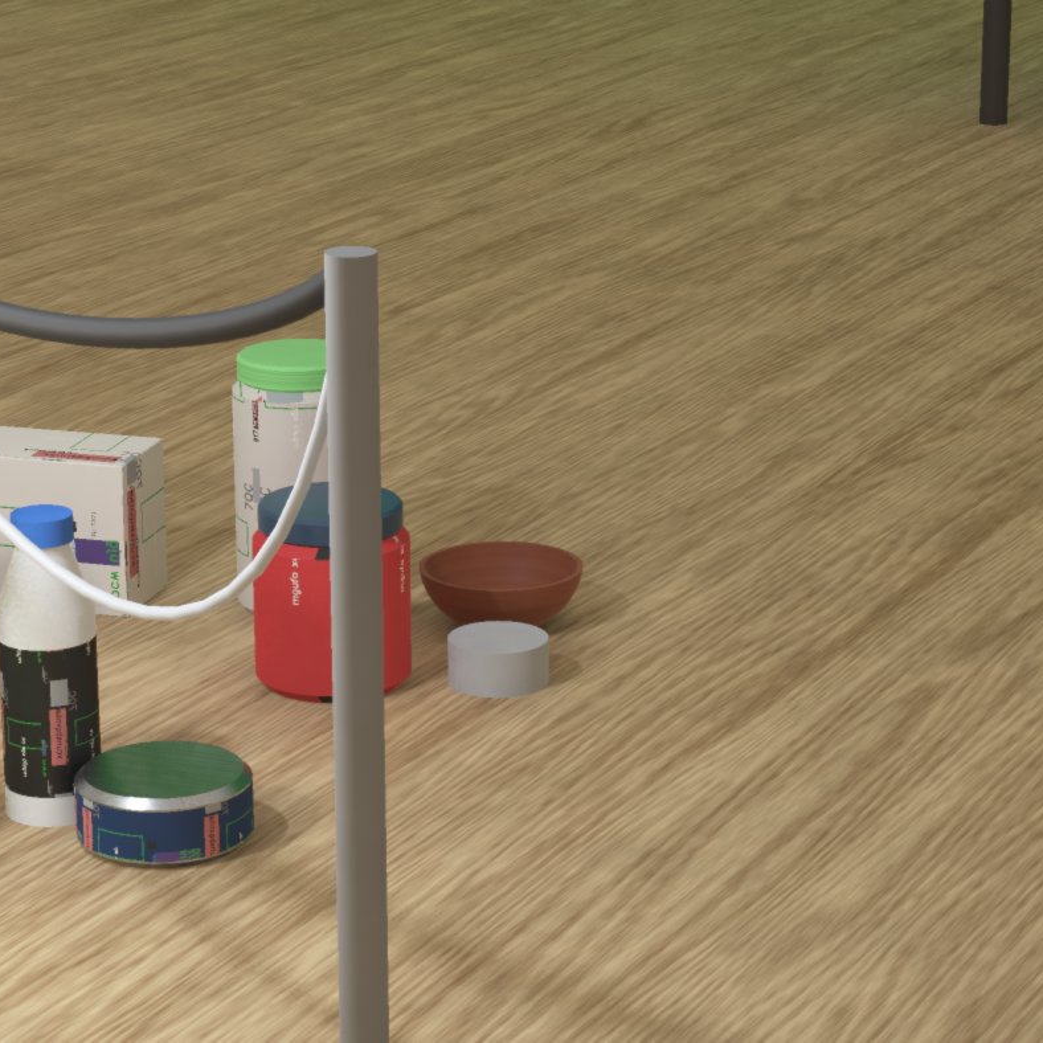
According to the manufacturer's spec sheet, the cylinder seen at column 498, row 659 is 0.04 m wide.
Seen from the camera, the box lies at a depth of 1.45 m.
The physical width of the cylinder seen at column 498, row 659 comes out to 0.04 m.
